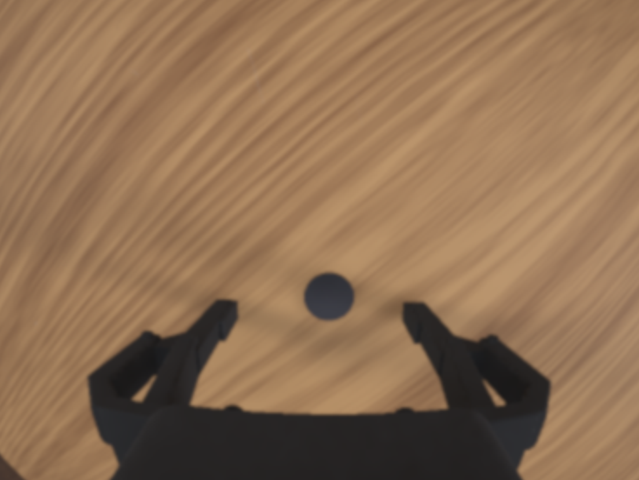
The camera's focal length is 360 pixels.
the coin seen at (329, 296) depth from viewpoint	16 cm.
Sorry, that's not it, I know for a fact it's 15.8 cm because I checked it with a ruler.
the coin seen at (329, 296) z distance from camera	15.8 cm.
